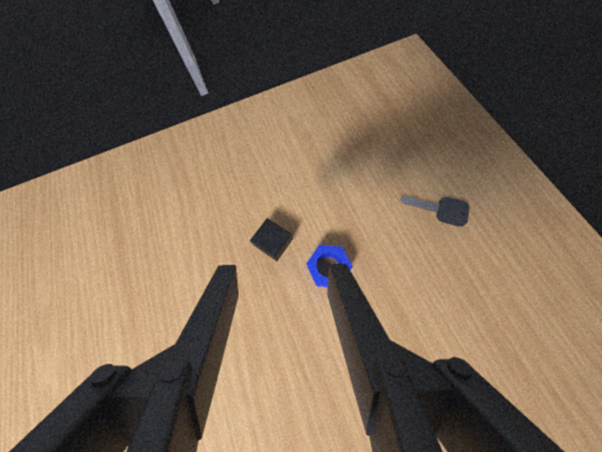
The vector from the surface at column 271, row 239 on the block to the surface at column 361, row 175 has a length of 4.3 inches.
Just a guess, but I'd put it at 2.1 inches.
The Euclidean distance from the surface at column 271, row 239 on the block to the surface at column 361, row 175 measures 4.3 inches.
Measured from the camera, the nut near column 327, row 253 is 8.1 inches away.
